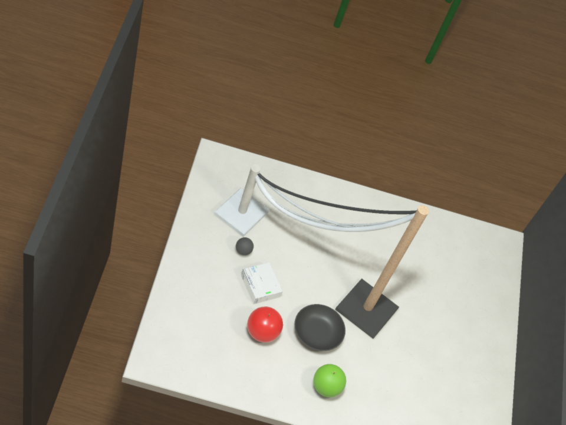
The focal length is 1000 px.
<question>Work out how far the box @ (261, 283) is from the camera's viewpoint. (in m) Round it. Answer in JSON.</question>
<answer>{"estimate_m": 2.3}</answer>
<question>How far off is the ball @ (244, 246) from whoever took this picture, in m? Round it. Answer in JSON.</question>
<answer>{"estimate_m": 2.3}</answer>
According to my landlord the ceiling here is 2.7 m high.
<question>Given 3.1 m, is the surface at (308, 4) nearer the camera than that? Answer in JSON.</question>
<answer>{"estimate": false}</answer>
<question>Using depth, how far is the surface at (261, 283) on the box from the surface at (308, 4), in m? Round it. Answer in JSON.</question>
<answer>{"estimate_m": 1.9}</answer>
